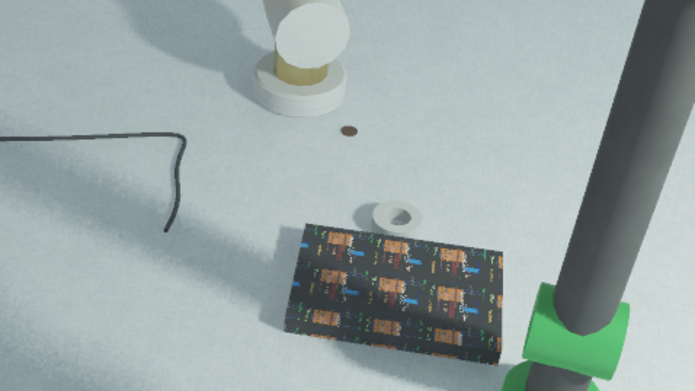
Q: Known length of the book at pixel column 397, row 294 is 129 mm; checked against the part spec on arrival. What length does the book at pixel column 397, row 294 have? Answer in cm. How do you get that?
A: Real span ≈ 12.9 cm, as given
No estimate is needed, so the answer is 12.9 cm.
